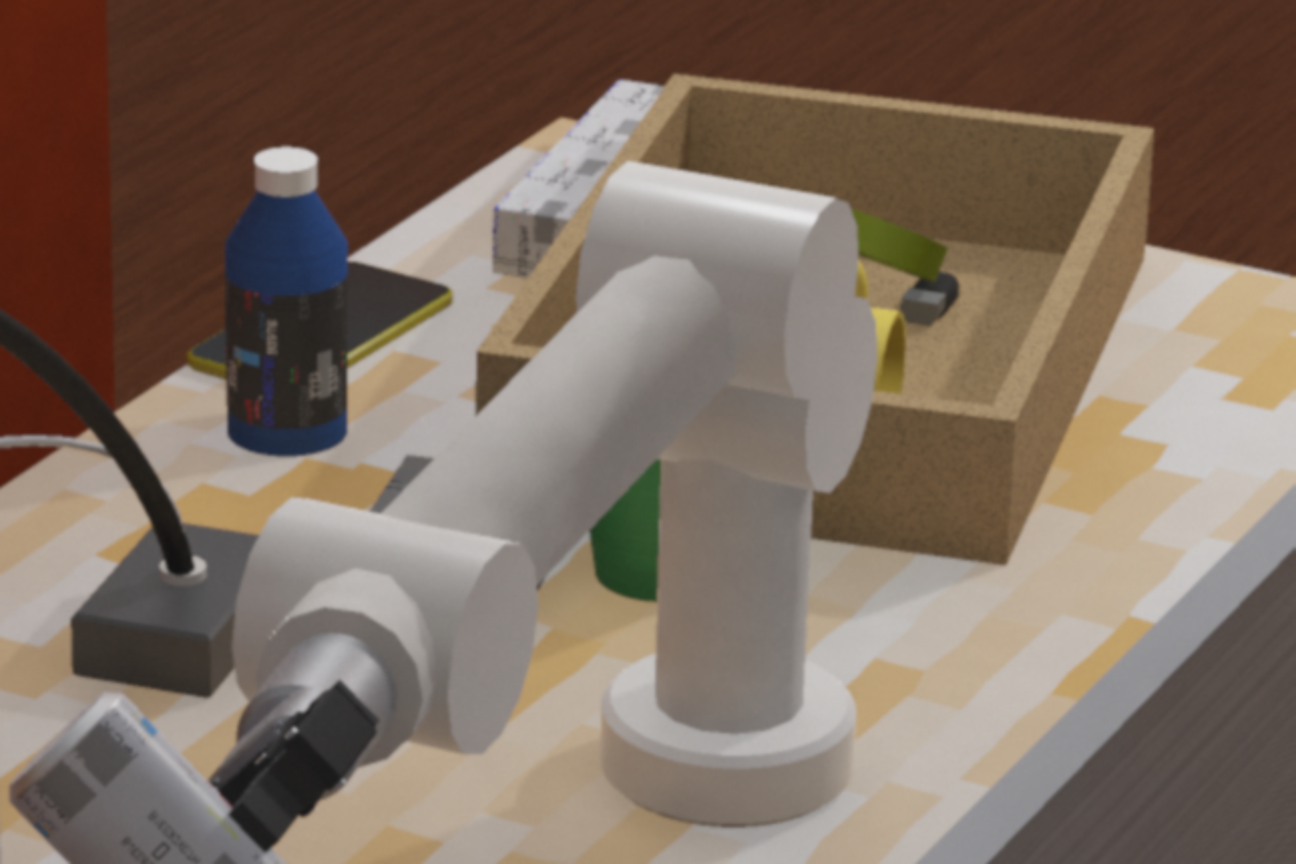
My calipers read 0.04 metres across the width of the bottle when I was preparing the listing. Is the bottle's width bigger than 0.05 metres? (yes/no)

no

